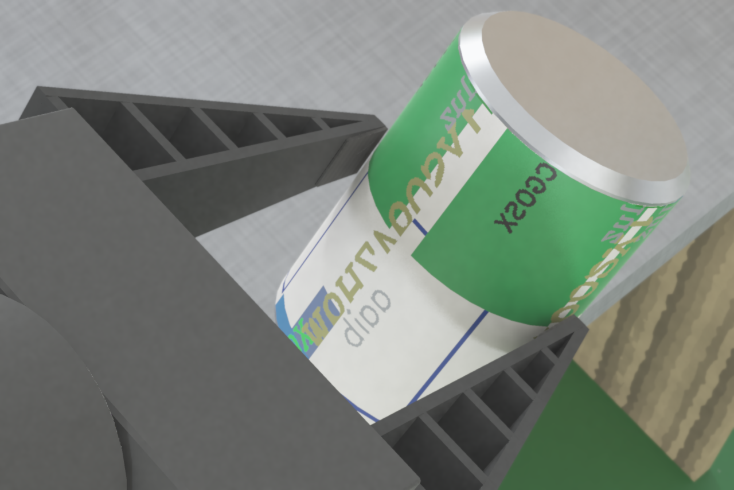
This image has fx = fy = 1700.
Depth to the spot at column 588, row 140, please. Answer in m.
It's about 0.431 meters away.
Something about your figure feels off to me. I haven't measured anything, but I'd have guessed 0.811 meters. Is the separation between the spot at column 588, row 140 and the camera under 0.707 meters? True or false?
true
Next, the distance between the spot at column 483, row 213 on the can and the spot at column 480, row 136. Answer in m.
approx 0.02 meters
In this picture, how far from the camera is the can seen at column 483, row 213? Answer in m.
Close to 0.434 meters.
